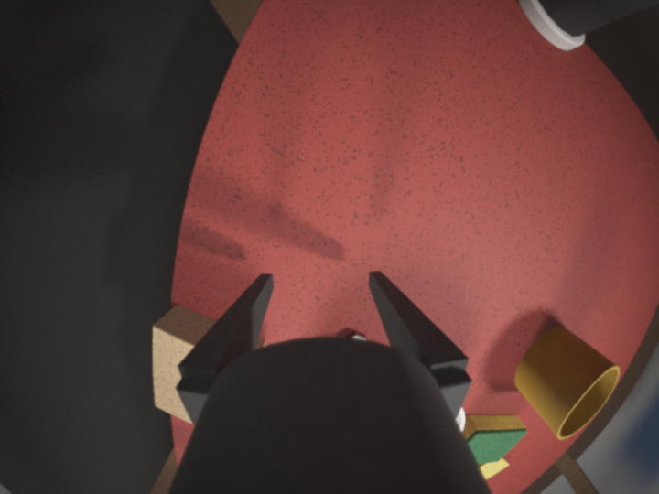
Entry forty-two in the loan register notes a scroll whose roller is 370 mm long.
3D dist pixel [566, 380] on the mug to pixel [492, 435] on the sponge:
110 mm
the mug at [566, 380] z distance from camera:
150 mm
